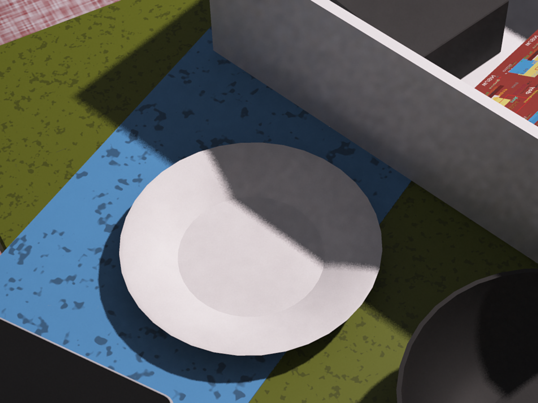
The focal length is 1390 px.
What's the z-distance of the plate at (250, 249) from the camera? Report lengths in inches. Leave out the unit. 38.7
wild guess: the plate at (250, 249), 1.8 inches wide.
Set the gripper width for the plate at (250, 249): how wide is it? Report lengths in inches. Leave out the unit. 7.1
